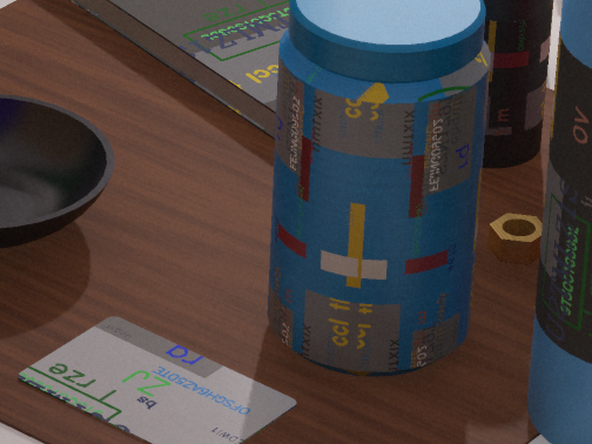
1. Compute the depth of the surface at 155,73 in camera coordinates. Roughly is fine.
1.5 meters
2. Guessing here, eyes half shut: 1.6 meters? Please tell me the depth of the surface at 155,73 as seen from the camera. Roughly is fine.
1.5 meters
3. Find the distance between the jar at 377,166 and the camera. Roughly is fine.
1.3 meters
